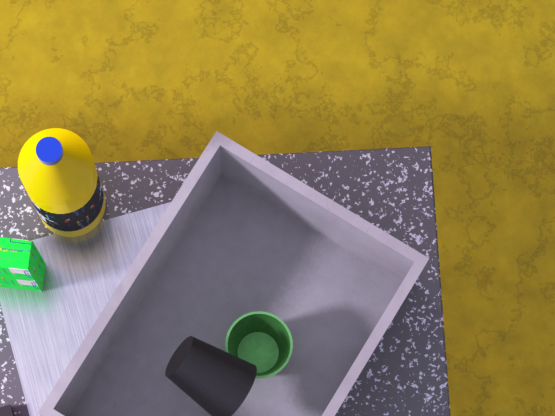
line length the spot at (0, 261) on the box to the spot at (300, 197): 0.37m
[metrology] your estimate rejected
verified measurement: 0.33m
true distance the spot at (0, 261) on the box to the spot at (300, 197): 0.33m
